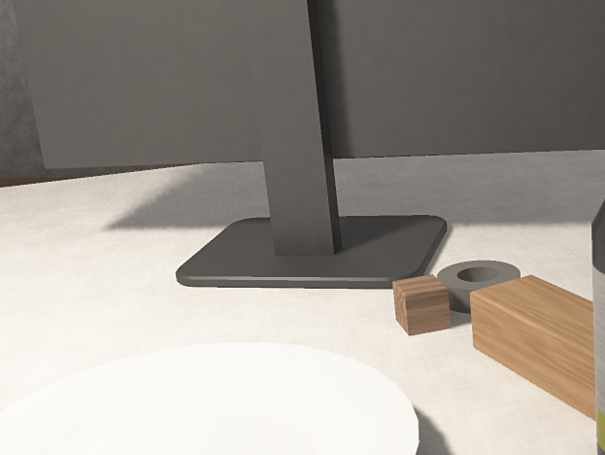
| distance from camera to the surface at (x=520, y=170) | 107.6 centimeters |
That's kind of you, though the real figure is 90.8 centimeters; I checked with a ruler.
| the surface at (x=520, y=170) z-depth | 90.8 centimeters |
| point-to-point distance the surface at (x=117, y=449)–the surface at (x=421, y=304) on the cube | 19.9 centimeters |
